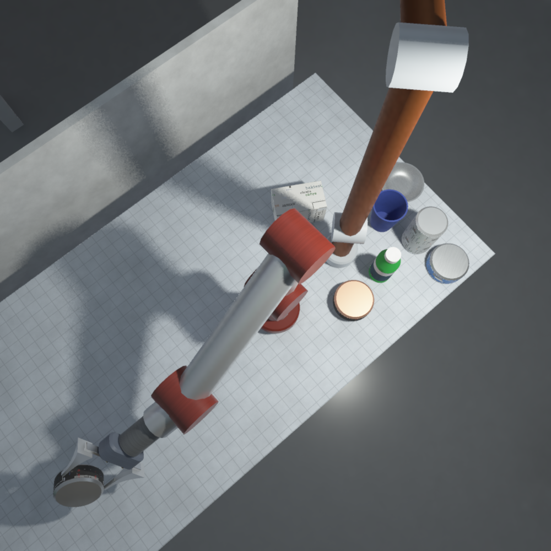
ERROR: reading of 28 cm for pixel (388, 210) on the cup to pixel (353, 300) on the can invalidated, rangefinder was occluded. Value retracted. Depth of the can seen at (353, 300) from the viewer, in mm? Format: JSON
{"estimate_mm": 1042}

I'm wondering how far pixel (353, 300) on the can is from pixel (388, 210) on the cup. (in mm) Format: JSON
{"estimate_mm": 231}

